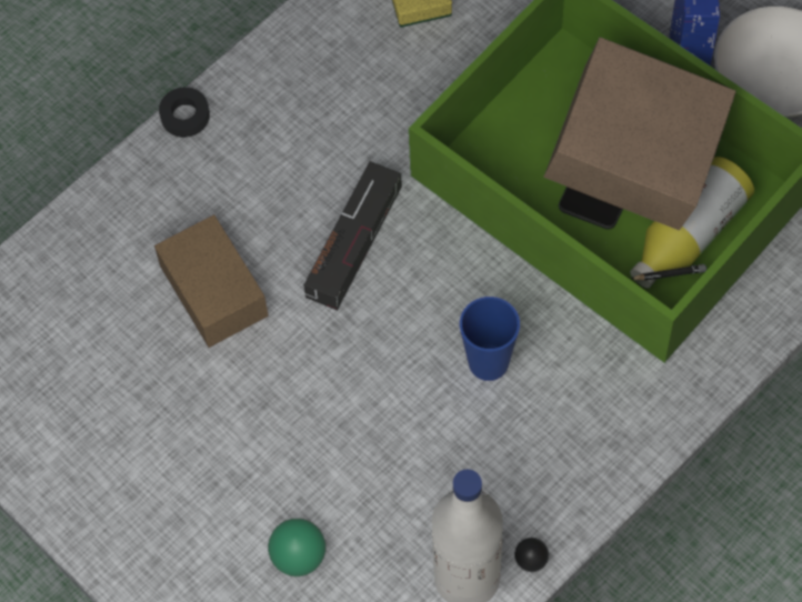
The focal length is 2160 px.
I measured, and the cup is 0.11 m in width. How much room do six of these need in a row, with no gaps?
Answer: 0.66 m.
